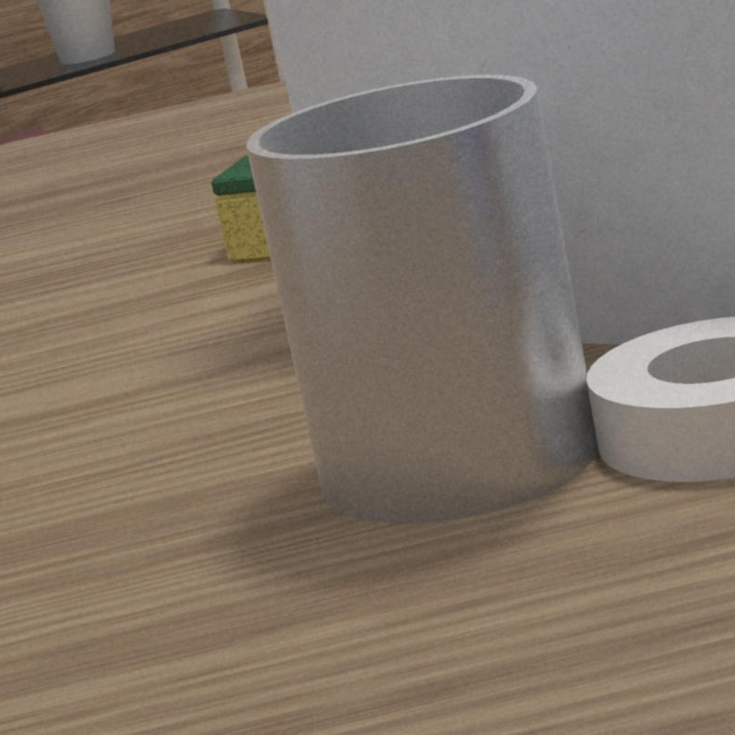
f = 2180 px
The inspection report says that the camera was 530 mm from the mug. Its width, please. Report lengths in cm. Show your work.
Depth ≈ 53.0 cm, as given
Endpoints: (286, 329), (568, 273)
Size in the image = √((568 − 286)² + (329 − 273)²) = 288 px
Physical size = depth × size in the image ÷ focal length = 53.0 × 288 ÷ 2180 = 7.0 cm
